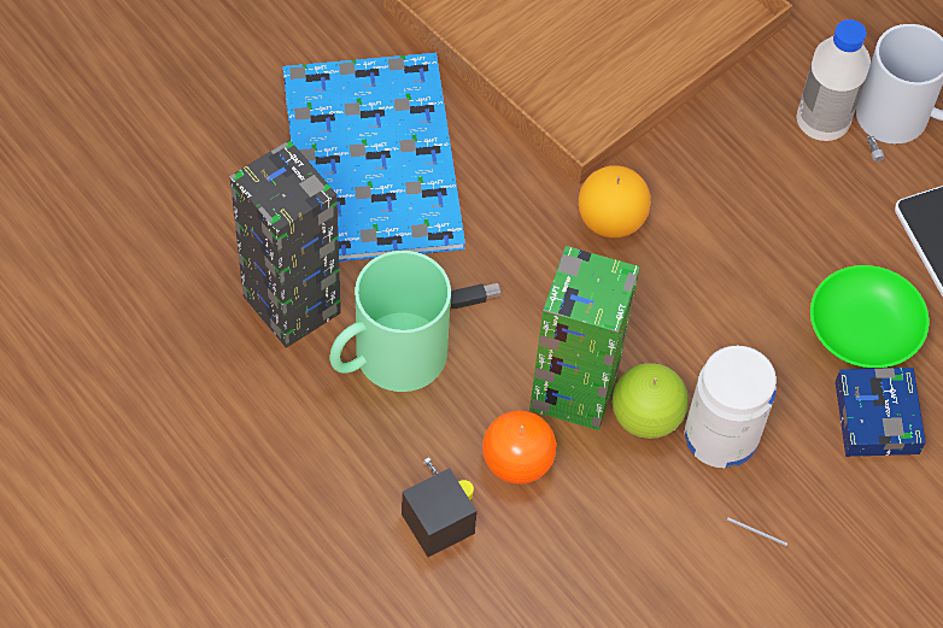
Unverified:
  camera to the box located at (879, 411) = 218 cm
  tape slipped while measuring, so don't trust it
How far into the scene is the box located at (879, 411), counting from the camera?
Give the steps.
Physical size ≈ 7.7 cm
Edges: (840, 414), (919, 409)
Apparent size = sqrt((919 - 840)^2 + (414 - 409)^2) = 79 px
Focal length ≈ 2150 px
Depth = focal length * physical size / apparent size = 2150 * 7.7 / 79 = 209.6 cm
